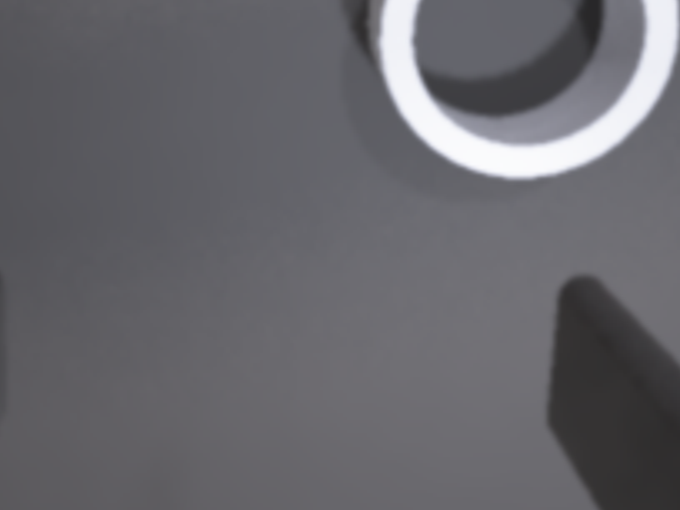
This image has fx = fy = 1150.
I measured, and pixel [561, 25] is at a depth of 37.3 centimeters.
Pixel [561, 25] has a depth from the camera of 37.3 centimeters.
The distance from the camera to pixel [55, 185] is 37.9 centimeters.
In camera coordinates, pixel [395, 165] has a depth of 38.4 centimeters.
